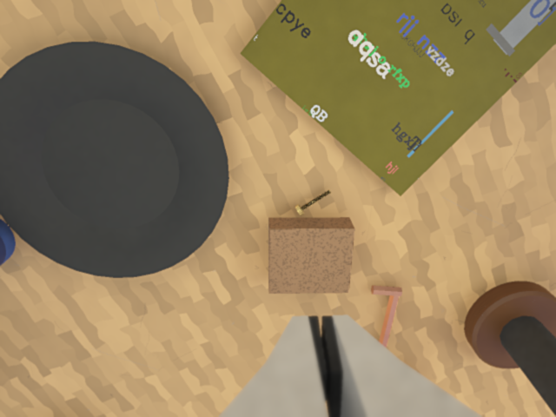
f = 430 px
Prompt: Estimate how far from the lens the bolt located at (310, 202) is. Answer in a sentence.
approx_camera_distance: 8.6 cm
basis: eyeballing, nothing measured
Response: The bolt located at (310, 202) sits about 35.7 cm away.

